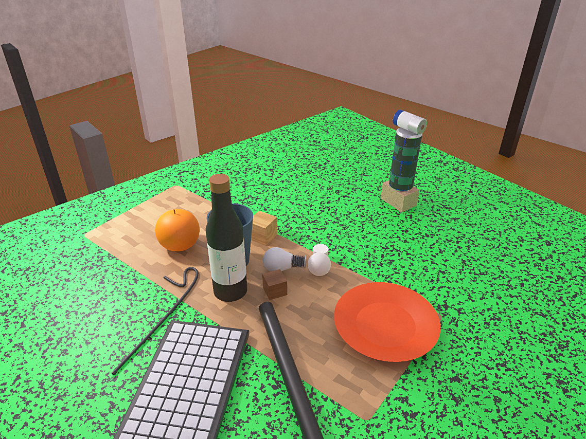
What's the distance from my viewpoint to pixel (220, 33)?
499.5 centimeters
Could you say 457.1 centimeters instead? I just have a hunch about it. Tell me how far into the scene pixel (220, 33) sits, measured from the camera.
499.5 centimeters
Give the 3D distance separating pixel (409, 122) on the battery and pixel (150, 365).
65.3 centimeters
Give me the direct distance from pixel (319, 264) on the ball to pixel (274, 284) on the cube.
9.2 centimeters
